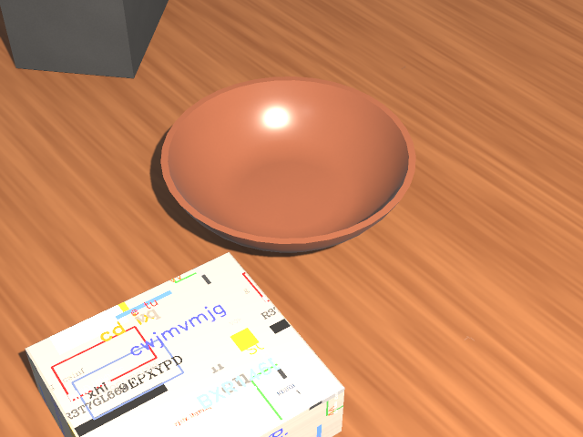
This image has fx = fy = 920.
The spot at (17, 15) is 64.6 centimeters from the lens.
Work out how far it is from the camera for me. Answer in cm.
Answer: 64.6 centimeters.
